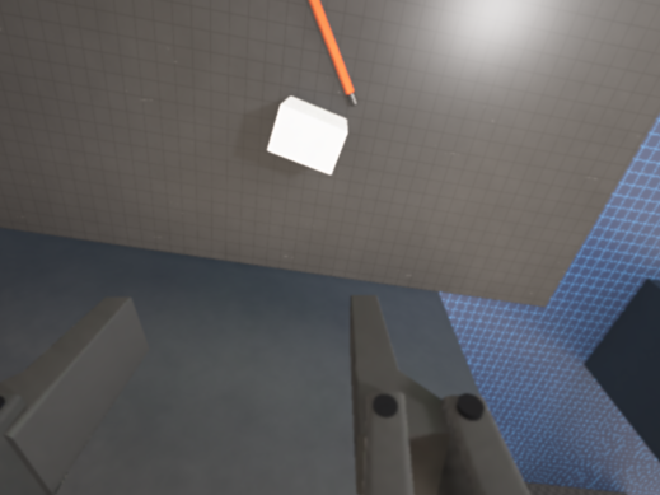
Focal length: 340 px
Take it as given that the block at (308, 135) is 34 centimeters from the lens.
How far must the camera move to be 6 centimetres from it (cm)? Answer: 28 centimetres
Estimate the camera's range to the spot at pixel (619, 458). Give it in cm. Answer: 207 centimetres
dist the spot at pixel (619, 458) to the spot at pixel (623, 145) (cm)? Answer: 258.4 centimetres
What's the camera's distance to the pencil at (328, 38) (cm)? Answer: 35.3 centimetres
